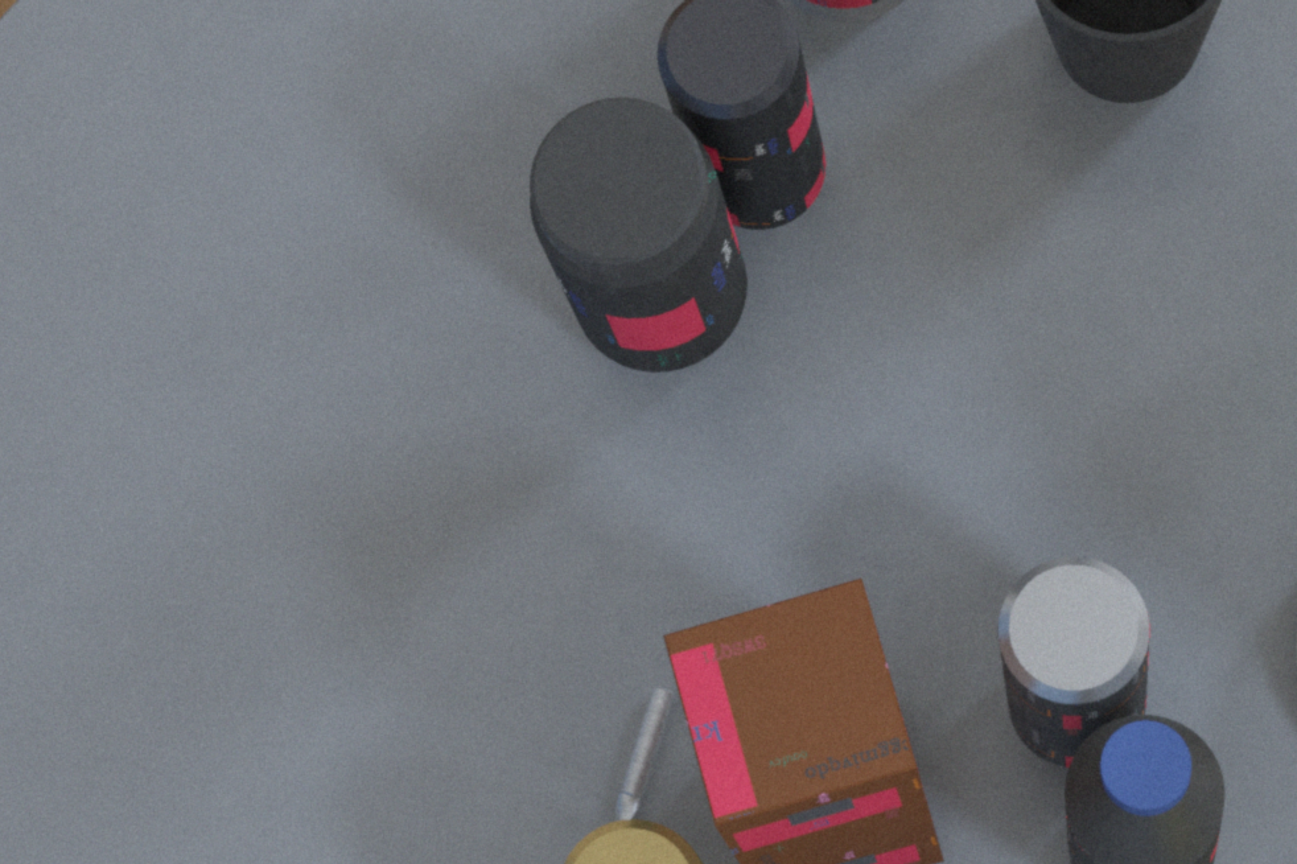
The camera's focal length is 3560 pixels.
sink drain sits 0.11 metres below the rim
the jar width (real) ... 0.07 metres
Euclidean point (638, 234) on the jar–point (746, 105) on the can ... 0.06 metres
